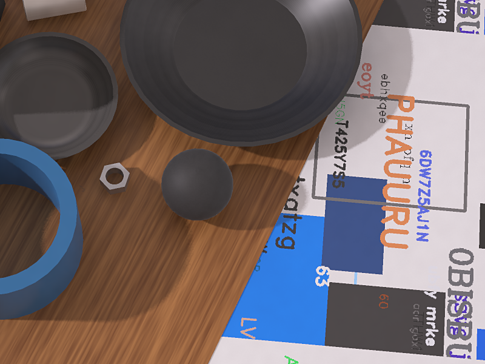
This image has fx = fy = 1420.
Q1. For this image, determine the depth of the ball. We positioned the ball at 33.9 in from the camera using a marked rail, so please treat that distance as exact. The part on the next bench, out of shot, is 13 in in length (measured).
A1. 33.9 in.

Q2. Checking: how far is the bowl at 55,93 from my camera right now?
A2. 36.4 in.

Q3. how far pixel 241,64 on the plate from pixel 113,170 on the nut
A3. 4.4 in.

